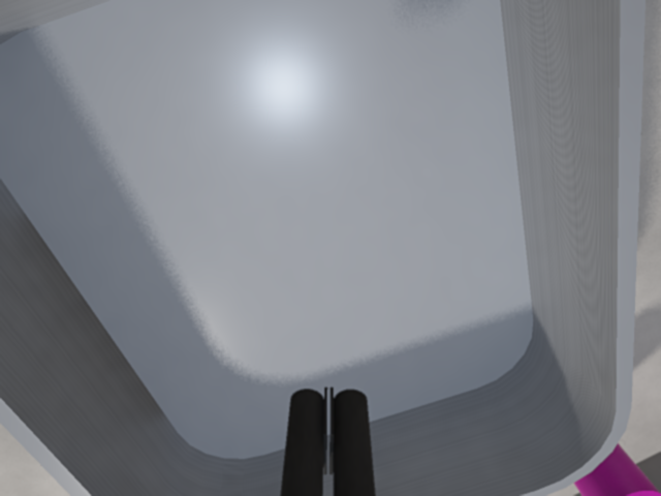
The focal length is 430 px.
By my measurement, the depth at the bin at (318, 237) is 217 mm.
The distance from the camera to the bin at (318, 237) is 217 mm.
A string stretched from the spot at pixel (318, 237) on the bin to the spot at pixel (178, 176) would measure 73 mm.
